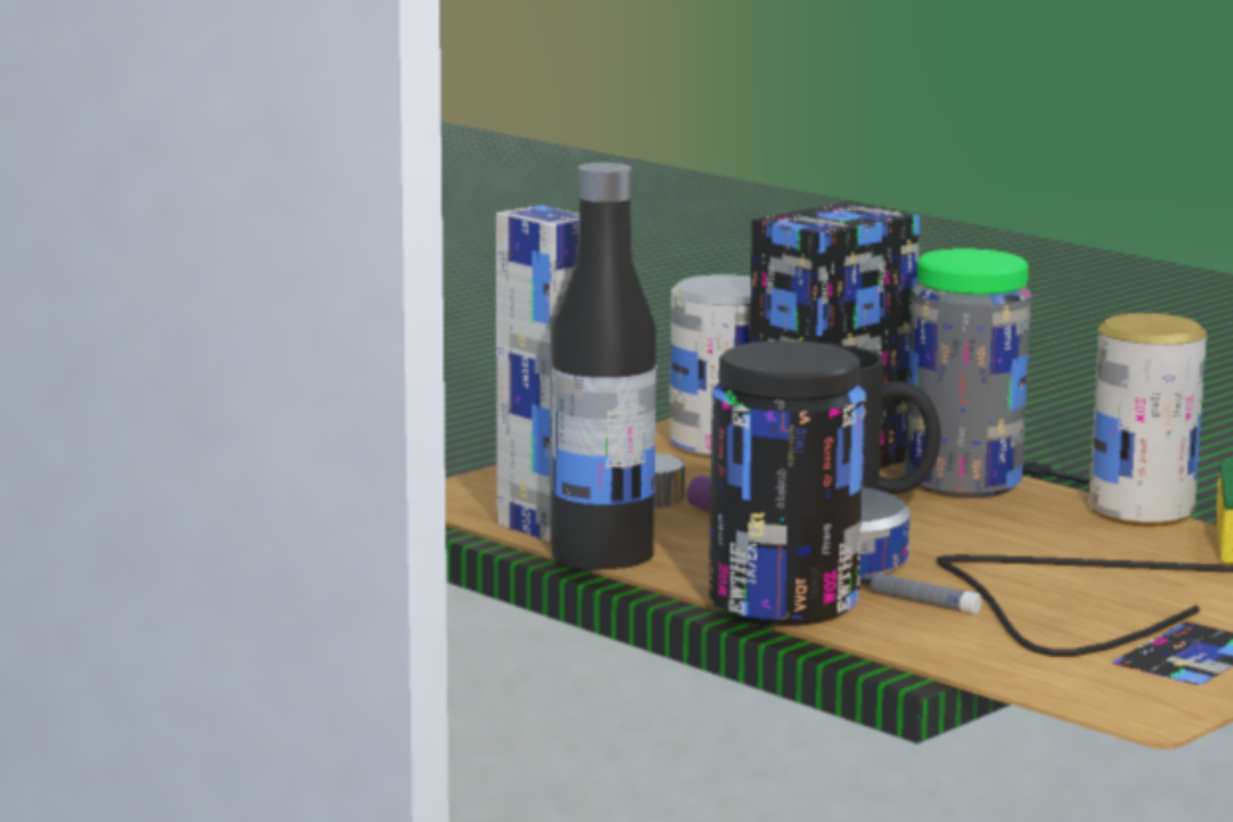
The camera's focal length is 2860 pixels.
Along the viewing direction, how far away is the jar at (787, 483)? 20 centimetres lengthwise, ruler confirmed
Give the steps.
Physical size: about 20.0 cm (your figure)
Opposite edges: (784, 624), (789, 342)
Apparent size = sqrt((789 - 784)^2 + (624 - 342)^2) = 282 px
Distance from the camera = focal length * physical size / apparent size = 2860 * 20.0 / 282 = 202.8 cm
